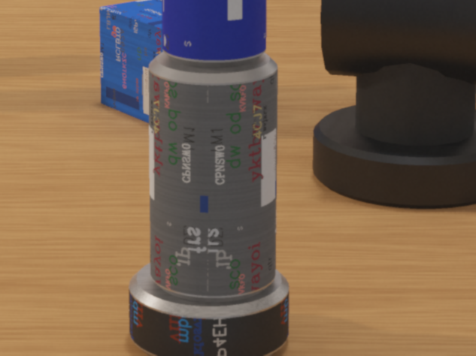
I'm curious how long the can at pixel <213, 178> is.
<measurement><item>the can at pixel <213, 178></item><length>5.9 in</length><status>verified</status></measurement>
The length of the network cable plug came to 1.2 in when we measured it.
5.9 in.

